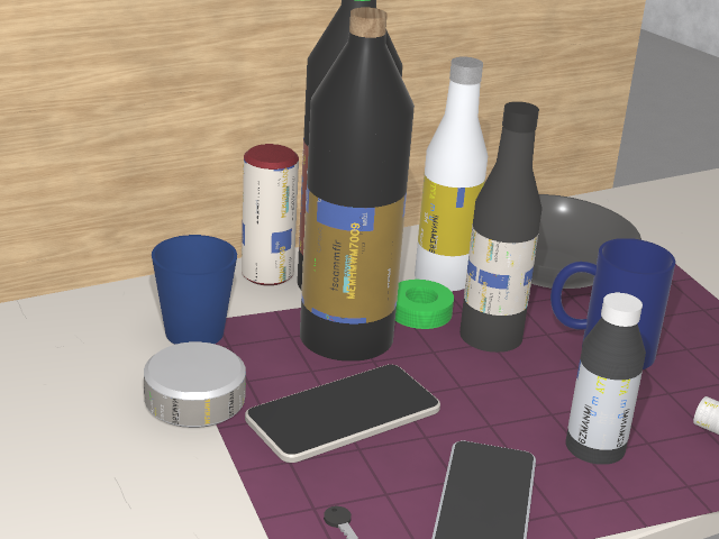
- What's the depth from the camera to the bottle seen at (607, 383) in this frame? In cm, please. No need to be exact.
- 98 cm or so.
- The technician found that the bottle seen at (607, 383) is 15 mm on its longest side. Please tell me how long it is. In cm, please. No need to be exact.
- About 15 cm, going by the photo. Is 15 mm a typo?
